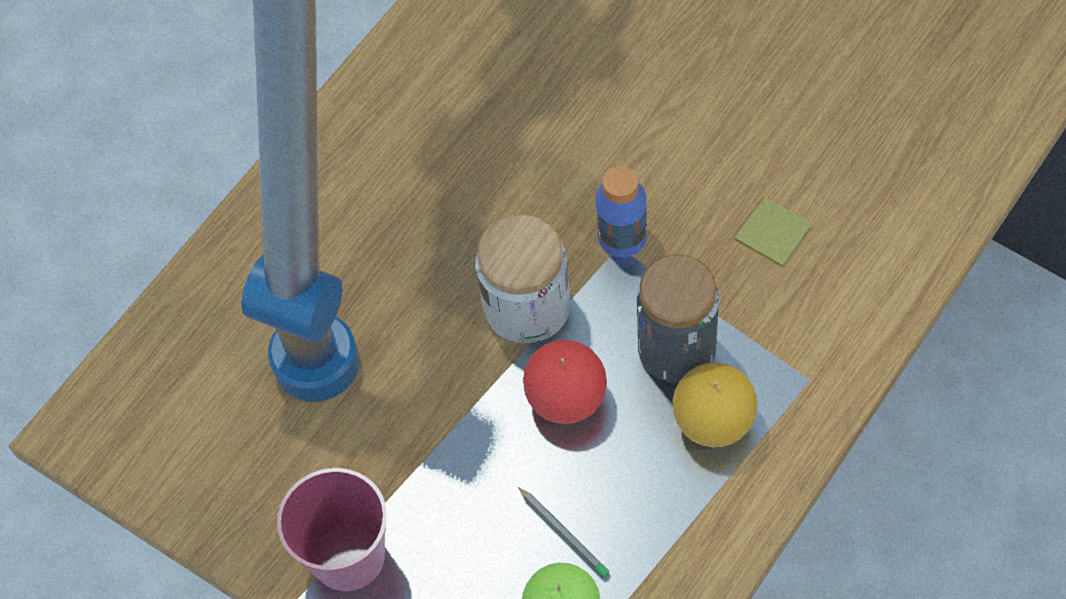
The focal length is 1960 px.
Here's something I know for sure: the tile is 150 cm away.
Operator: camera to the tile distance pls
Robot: 150 cm
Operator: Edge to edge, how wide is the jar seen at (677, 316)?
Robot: 6 cm
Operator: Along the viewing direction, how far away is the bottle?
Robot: 144 cm
